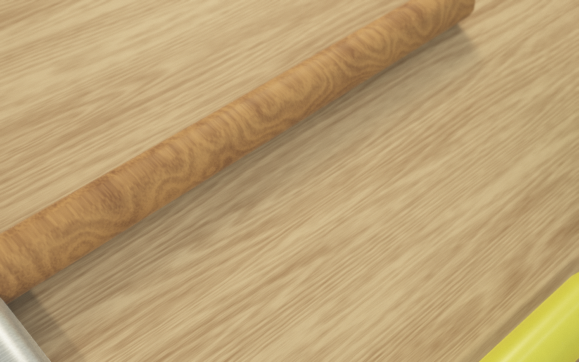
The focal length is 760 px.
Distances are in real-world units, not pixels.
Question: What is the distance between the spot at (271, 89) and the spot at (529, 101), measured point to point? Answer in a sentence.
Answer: I'd say 15.1 cm.

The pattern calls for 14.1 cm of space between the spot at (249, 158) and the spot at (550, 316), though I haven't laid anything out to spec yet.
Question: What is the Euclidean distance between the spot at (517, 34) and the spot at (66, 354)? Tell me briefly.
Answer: Approximately 31 cm.

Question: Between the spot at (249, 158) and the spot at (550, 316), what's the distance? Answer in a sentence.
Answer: They're about 15.1 cm apart.

